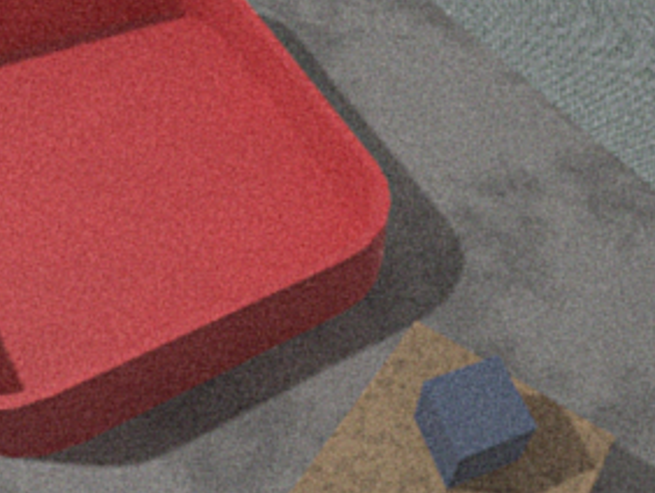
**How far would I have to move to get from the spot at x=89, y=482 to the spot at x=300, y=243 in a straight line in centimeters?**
15

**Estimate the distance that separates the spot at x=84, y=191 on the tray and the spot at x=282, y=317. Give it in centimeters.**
14

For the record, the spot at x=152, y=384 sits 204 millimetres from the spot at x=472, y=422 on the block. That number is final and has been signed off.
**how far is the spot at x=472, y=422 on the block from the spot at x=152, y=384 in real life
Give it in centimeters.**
20.4

